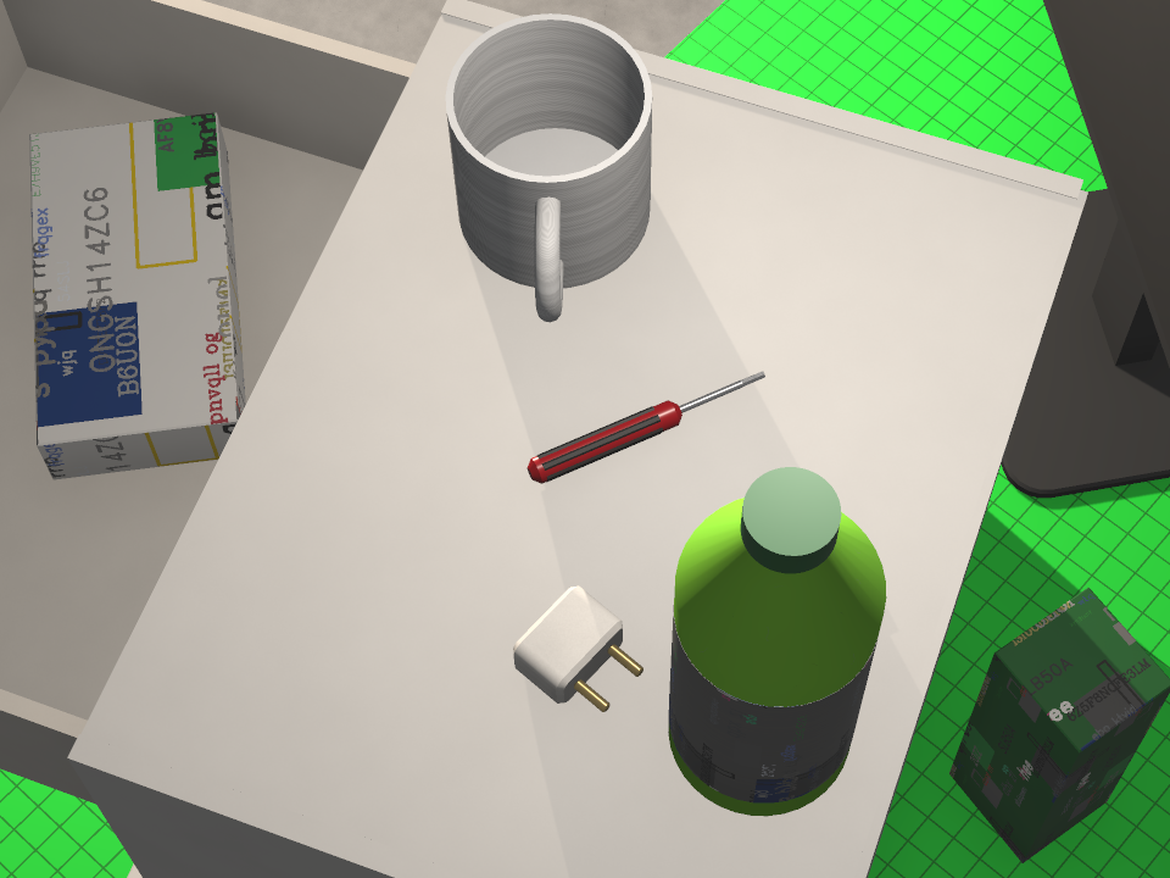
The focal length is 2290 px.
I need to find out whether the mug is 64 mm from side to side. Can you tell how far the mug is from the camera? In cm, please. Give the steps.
Actual span ≈ 7.8 cm
Opposite edges: (453, 167), (650, 167)
Span in the image = 650 − 453 = 197 px
Depth = focal length × actual span ÷ span in the image = 2290 × 7.8 ÷ 197 = 90.7 cm
